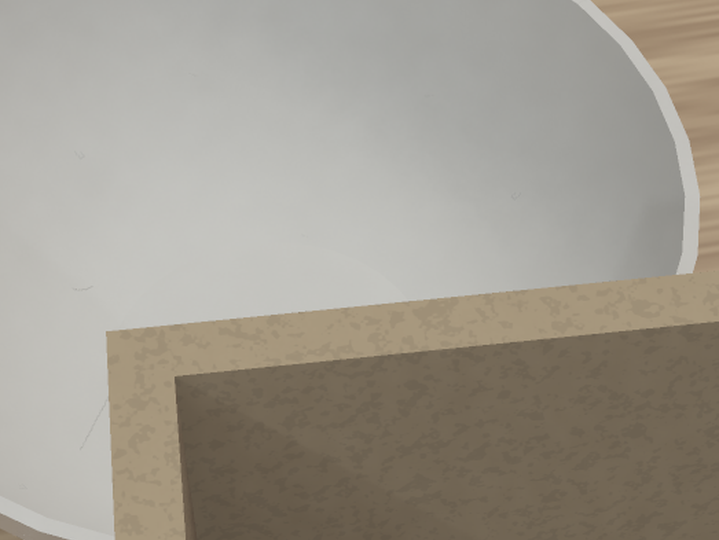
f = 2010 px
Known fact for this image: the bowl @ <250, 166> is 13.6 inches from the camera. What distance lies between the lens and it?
13.6 inches.
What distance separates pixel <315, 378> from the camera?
Roughly 7 inches.
